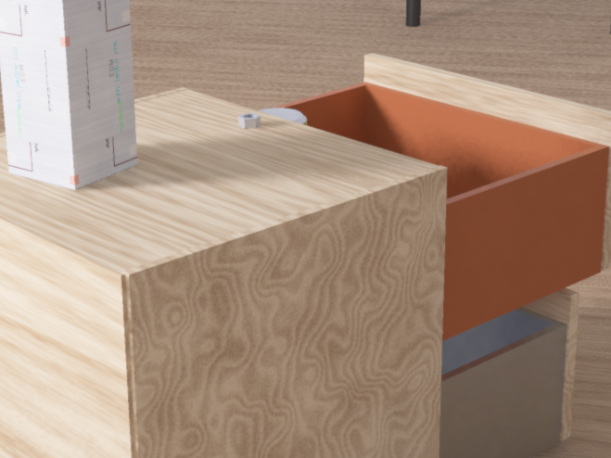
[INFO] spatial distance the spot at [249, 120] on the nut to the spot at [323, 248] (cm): 20.7
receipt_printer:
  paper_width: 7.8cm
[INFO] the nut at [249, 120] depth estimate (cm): 125.9
